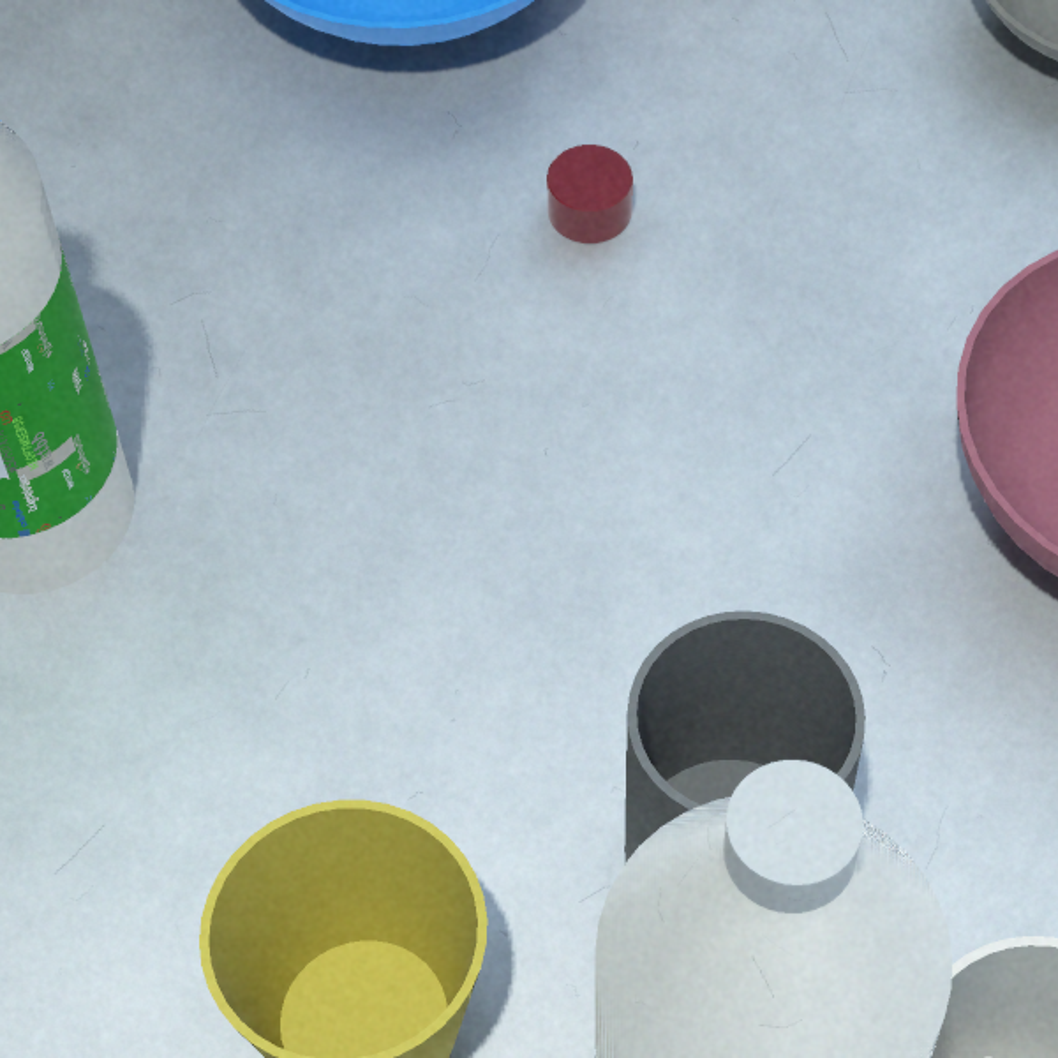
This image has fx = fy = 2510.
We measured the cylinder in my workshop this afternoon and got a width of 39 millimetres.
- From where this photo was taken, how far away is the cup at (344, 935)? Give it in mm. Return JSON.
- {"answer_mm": 980}
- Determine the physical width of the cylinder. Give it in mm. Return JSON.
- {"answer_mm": 39}
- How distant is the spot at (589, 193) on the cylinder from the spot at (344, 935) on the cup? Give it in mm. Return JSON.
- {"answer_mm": 371}
